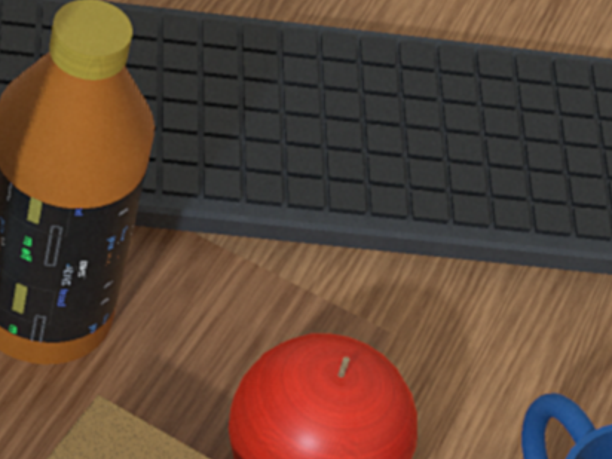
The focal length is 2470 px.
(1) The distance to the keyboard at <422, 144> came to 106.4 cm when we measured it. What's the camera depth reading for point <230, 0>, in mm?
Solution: 1122 mm
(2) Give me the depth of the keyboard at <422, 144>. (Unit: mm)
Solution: 1064 mm
